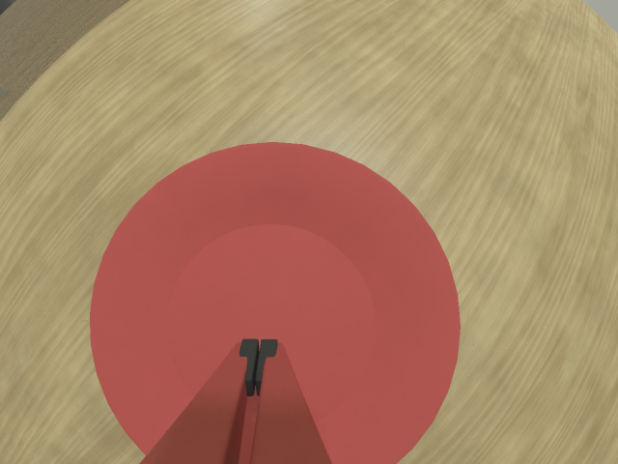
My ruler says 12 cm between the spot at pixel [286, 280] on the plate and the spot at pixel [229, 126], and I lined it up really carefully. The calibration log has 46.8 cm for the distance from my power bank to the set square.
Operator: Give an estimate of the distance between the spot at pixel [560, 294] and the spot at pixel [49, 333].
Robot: About 40.3 cm
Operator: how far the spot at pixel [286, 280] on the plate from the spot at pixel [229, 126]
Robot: 12 cm
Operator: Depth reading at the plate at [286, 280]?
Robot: About 18.4 cm
